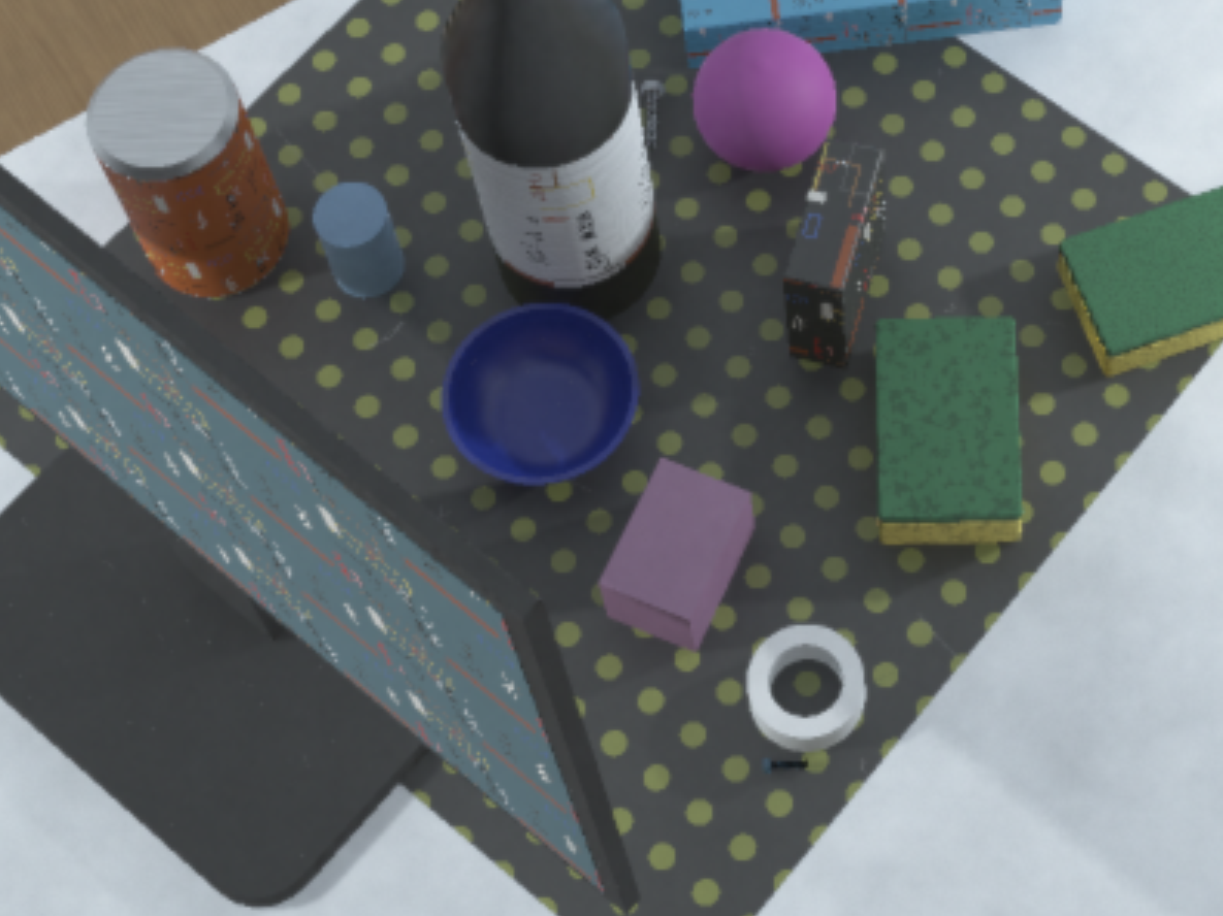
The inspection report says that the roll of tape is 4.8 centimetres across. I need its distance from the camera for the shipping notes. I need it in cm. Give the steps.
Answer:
Real span = 4.8 cm, as given
Edge pixels: (747, 688), (862, 688)
Apparent span = 862 - 747 = 115 px
Focal length: about 2870 px
Depth = focal length * real span / apparent span = 2870 * 4.8 / 115 = 119.8 cm
